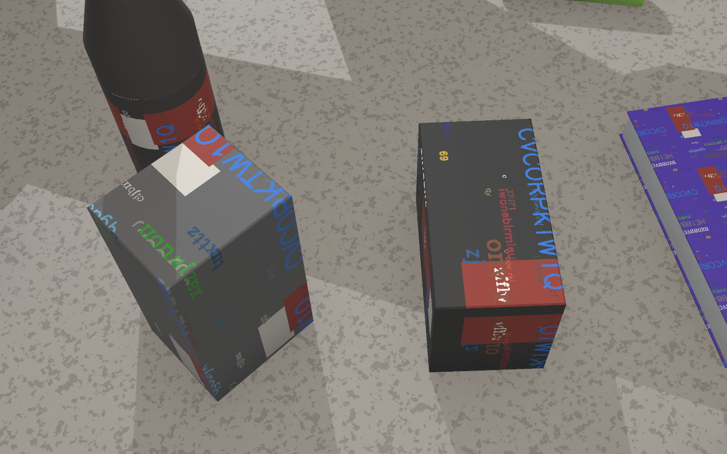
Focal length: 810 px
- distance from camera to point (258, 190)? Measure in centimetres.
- 38.8 cm
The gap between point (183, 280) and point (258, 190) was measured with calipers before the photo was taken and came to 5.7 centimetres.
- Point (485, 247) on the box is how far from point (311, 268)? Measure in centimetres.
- 13.1 cm
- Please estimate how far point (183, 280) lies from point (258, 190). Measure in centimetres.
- 5.7 cm
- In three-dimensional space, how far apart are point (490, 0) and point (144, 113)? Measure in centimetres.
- 32.2 cm
